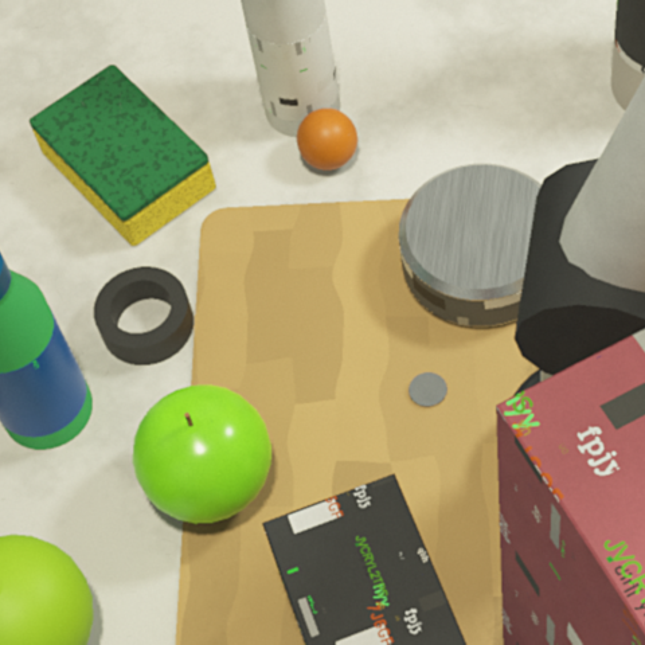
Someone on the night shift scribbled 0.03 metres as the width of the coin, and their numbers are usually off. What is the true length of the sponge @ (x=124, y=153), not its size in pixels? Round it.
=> 0.09 metres
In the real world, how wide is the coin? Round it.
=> 0.02 metres
